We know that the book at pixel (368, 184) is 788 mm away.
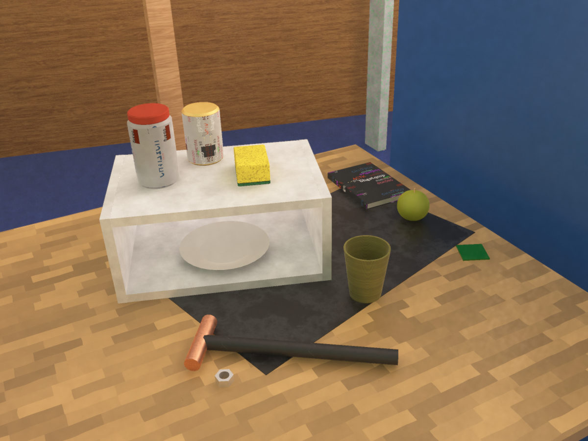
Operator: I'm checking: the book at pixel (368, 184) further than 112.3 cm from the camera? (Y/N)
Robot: N
